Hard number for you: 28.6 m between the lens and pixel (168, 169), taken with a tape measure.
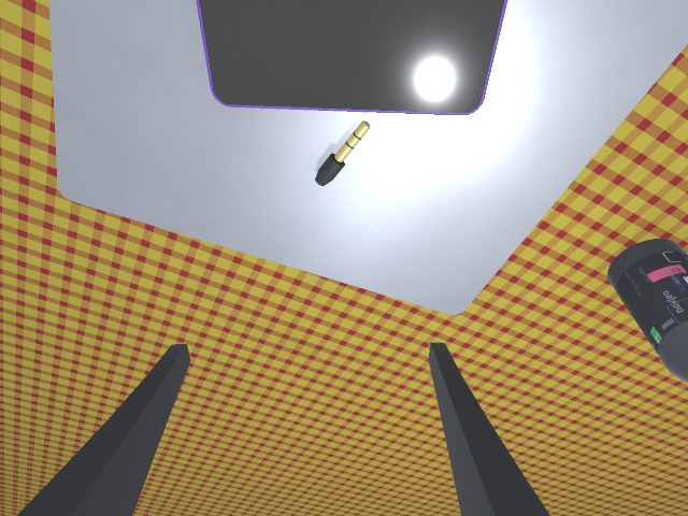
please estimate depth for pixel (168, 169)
Roughly 28.6 centimeters. The 28.6 m figure must have the wrong number or unit.
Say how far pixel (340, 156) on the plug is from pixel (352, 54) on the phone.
about 6 centimeters
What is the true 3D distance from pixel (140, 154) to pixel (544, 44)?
about 25 centimeters
